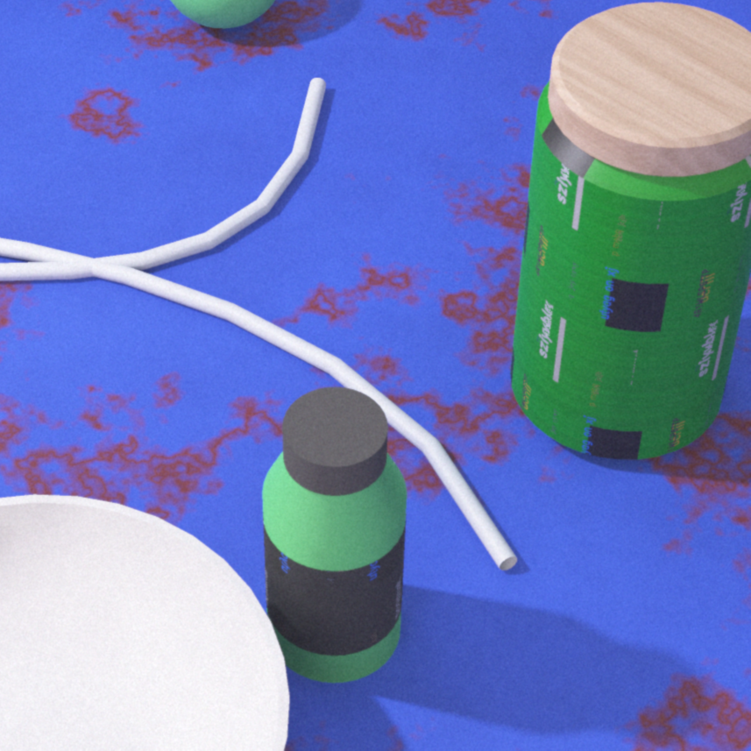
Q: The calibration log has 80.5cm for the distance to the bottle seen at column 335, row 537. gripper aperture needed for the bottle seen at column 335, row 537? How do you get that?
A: Depth ~ 80.5 cm (from the question)
Opposite edges: (264, 534), (405, 534)
Span in the image = 405 - 264 = 141 px
Focal length ~ 2000 px
True span = depth * span in the image / focal length = 80.5 * 141 / 2000 = 5.7 cm
